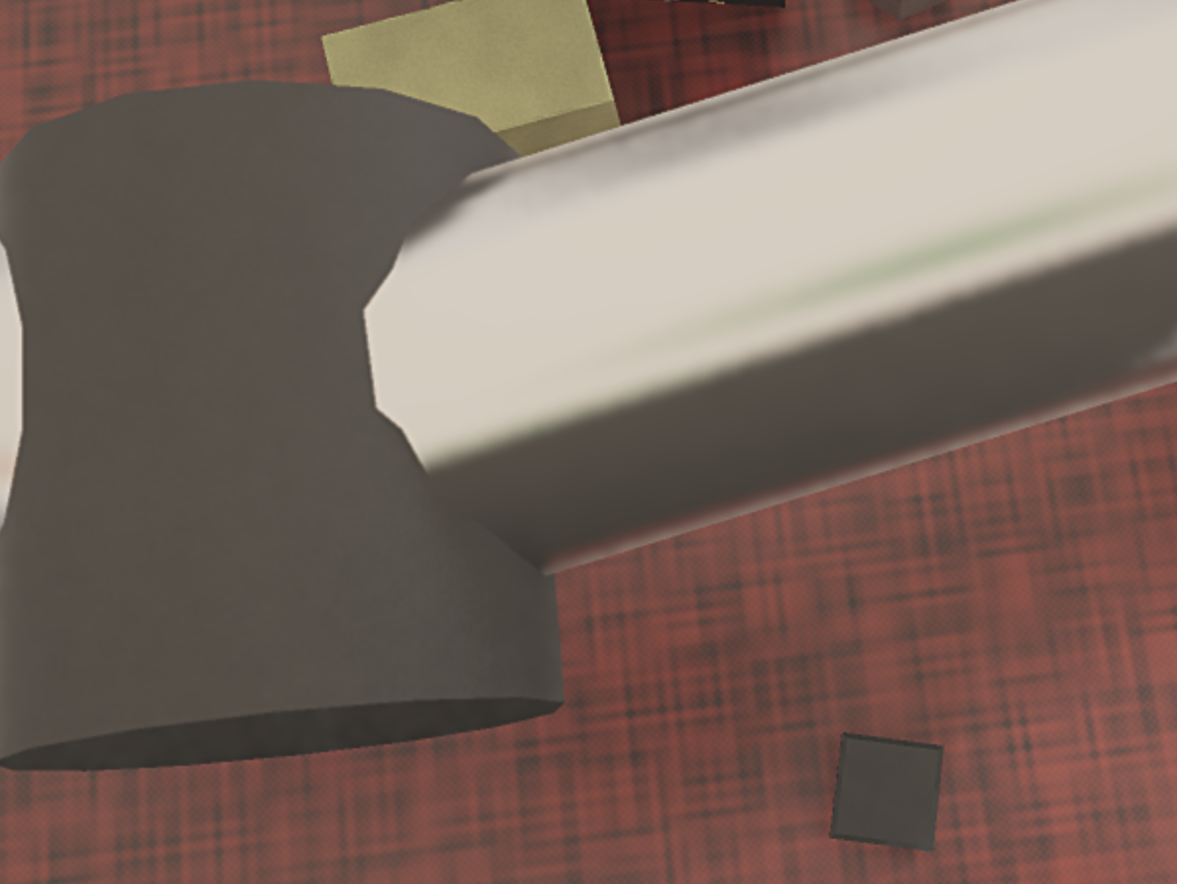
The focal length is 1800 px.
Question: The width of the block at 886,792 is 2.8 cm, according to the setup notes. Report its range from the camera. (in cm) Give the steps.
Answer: Real span ~ 2.8 cm (from the question)
Endpoints: (835, 785), (937, 798)
Apparent span = sqrt((937 - 835)**2 + (798 - 785)**2) = 103 px
Distance from the camera = focal length * real span / apparent span = 1800 * 2.8 / 103 = 48.9 cm
